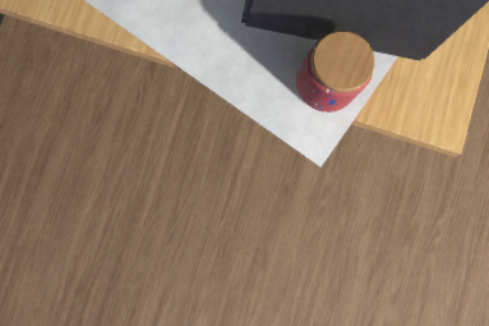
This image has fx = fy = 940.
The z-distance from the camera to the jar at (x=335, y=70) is 117.6cm.
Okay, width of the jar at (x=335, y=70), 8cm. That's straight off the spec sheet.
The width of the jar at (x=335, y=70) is 8cm.
